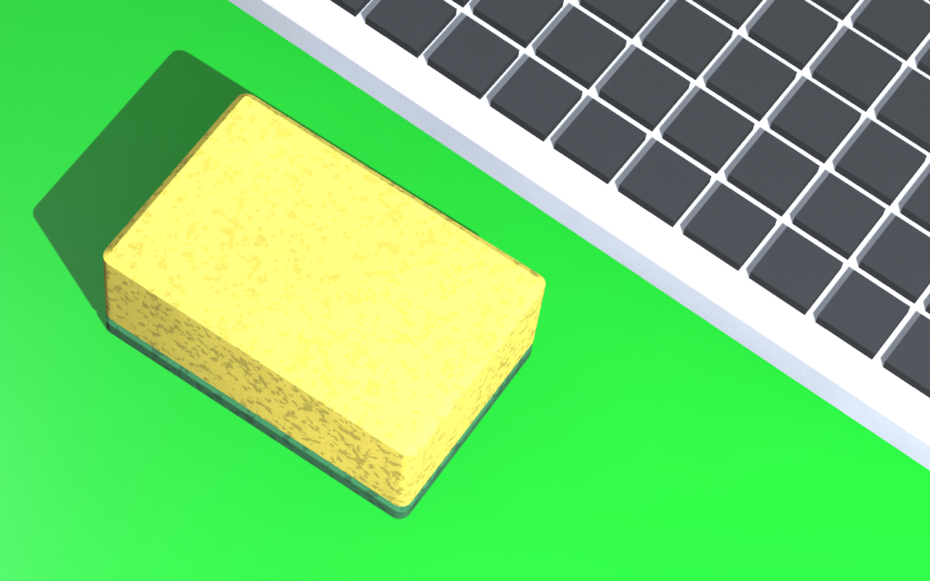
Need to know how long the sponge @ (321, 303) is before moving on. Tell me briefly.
Roughly 9.2 cm at its longest.
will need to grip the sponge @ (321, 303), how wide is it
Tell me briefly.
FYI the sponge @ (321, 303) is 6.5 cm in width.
6.5 cm wide.
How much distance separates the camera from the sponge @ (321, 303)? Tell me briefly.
It's 67.9 cm away.
